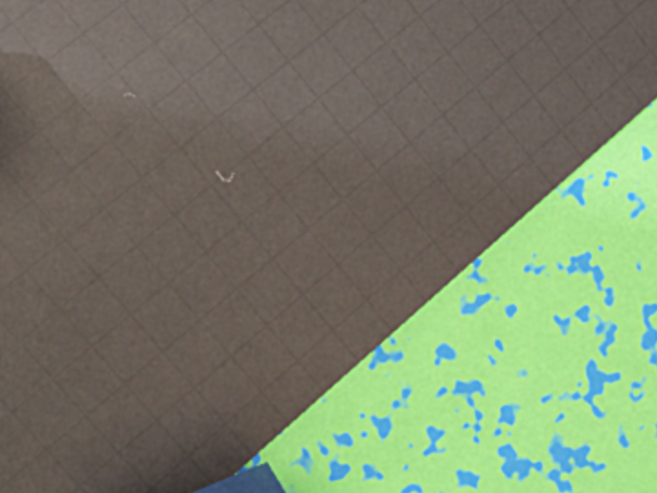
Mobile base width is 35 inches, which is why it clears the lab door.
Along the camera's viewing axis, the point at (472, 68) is 8.7 inches out.
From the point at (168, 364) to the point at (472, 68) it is 5 inches.
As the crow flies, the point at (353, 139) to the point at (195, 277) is 2.4 inches.
